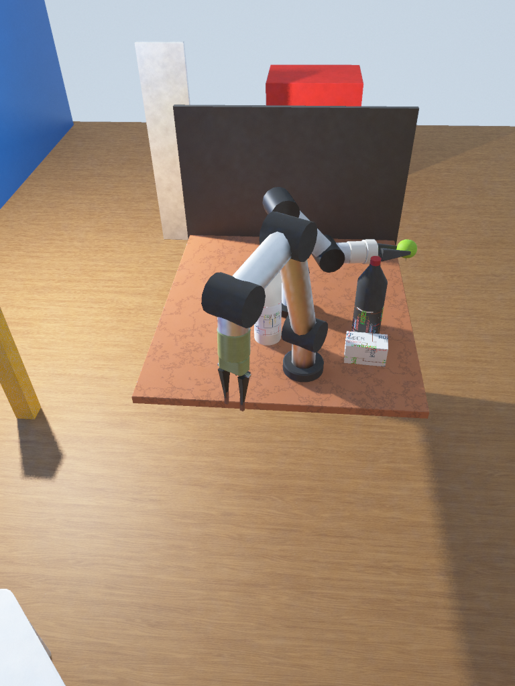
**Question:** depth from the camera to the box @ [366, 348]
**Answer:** Approx. 162.8 centimetres.

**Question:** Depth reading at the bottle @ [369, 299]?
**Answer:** Approx. 159.6 centimetres.

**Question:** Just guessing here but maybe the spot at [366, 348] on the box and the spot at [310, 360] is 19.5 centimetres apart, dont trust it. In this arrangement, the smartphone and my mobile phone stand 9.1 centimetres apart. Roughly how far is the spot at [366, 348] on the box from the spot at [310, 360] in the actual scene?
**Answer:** Approx. 17.8 centimetres.

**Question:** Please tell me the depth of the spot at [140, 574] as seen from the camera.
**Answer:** Approx. 207 centimetres.

